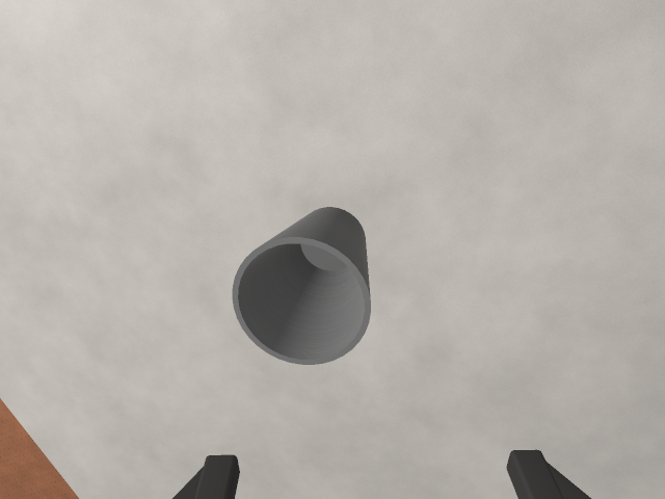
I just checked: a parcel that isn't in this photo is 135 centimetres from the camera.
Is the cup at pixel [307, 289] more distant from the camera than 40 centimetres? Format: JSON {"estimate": false}
